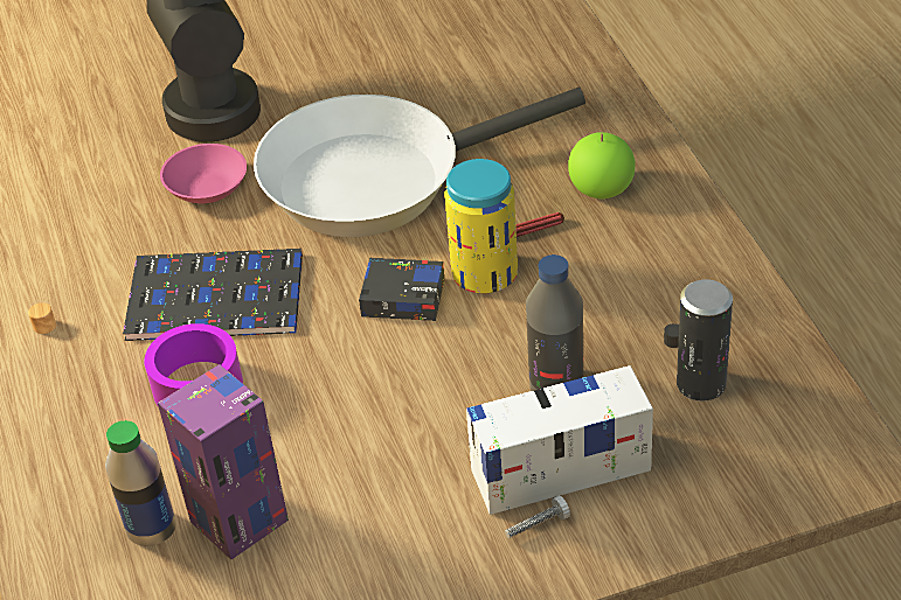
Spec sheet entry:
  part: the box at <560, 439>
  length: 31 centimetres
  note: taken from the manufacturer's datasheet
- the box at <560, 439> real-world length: 31 centimetres
